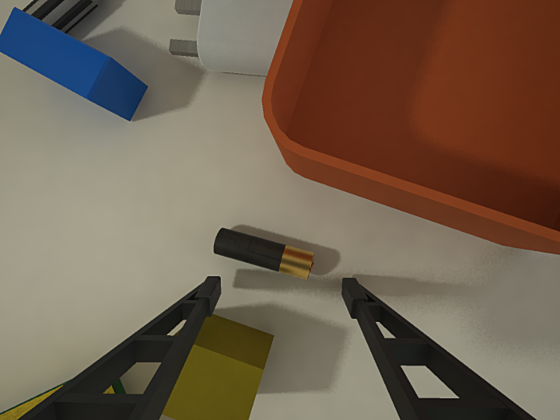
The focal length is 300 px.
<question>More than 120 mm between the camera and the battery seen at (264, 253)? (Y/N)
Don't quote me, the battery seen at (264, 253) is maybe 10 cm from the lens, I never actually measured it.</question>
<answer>Y</answer>
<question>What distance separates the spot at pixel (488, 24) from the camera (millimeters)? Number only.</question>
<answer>152</answer>
